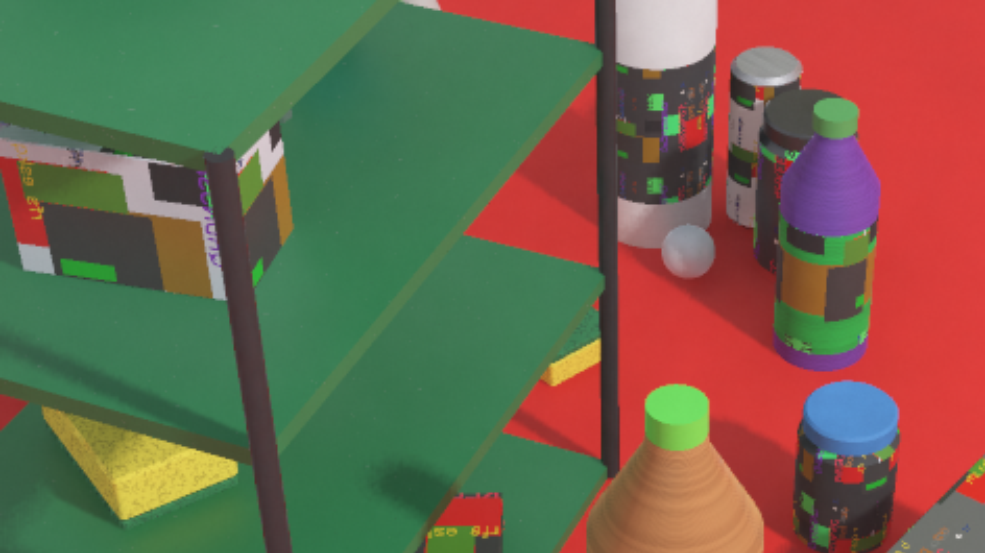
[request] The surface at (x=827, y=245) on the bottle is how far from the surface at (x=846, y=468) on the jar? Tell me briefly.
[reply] Roughly 0.7 feet.
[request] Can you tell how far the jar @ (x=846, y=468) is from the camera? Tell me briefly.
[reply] Somewhere near 4.4 feet.
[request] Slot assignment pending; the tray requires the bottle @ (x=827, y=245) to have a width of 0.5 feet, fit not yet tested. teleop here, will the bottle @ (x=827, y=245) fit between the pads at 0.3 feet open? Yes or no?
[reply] yes
